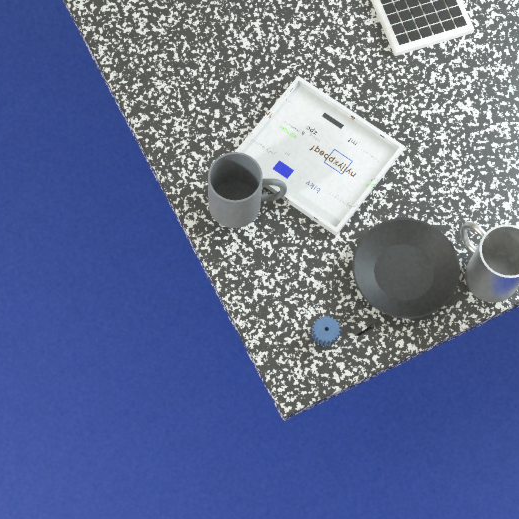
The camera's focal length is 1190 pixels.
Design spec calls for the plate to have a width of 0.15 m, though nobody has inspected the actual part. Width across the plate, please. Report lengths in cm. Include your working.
Depth ≈ 172.3 cm
Opposite edges: (352, 268), (459, 268)
Span in the image = 459 − 352 = 107 px
True span = depth × span in the image / focal length = 172.3 × 107 / 1190 = 15.5 cm
